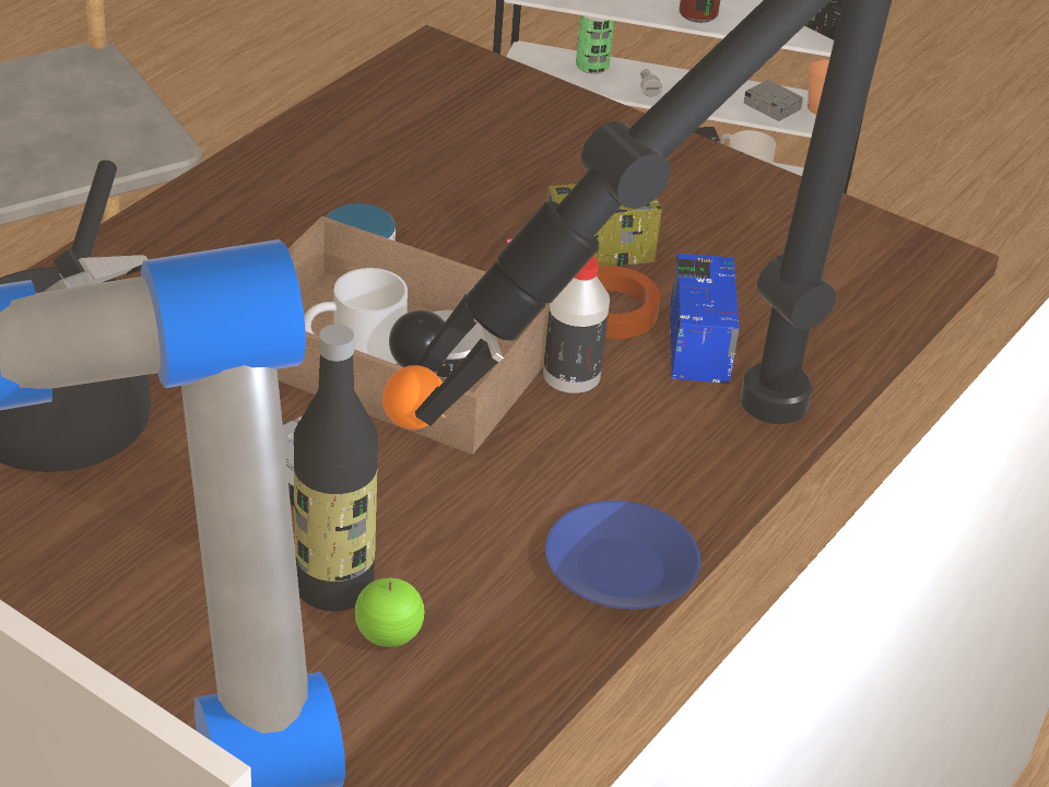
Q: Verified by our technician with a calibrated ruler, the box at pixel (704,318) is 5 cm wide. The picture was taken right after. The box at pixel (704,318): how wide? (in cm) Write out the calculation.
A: Real size: about 5.0 cm (your figure)
So the width is 5.0 cm.
